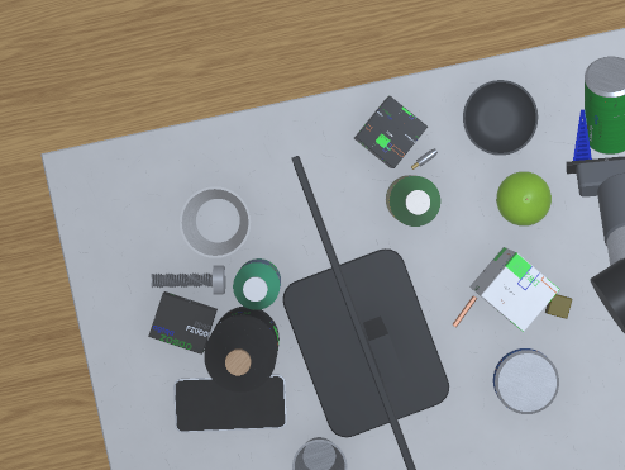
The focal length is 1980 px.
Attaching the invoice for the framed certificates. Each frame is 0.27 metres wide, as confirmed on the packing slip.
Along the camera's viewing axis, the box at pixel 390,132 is 2.5 metres out.
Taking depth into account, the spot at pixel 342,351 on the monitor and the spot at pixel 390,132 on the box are 0.32 metres apart.
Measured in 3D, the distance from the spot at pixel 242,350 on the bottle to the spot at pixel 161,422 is 0.35 metres.
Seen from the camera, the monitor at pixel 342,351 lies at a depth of 2.62 metres.
